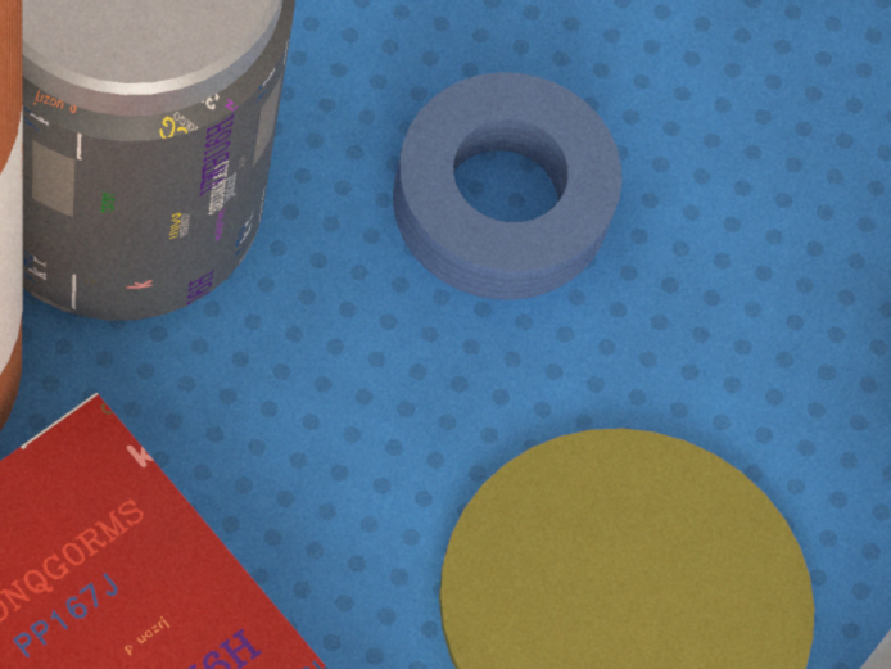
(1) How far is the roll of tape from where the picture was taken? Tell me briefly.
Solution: That's 36in.
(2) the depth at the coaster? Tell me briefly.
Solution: I'd estimate 34.5in.
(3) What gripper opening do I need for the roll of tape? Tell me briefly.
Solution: I'd say 2.4in.
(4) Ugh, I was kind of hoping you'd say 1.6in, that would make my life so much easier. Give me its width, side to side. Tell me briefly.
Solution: Just about 2.4in.
